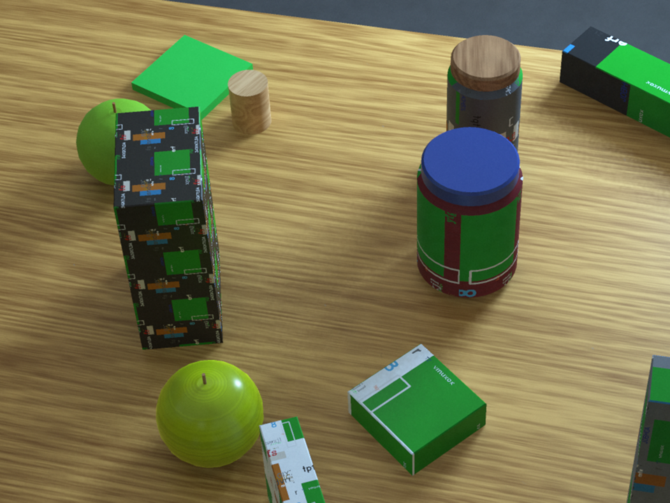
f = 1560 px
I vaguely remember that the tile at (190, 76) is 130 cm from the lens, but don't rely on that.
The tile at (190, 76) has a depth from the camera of 145.1 cm.
